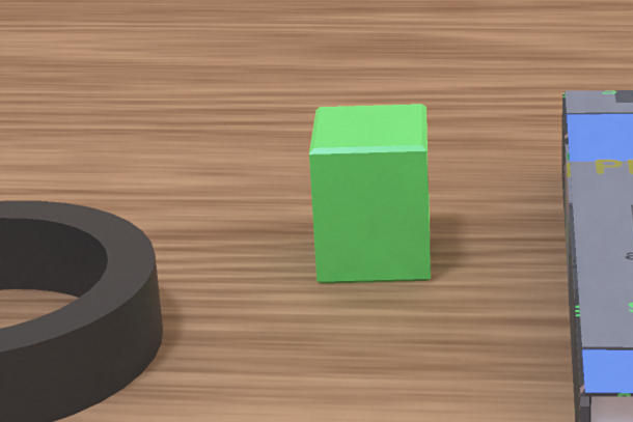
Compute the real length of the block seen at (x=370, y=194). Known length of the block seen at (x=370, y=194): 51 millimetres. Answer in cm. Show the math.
Real size = 5.1 cm (given)
So the length is 5.1 cm.
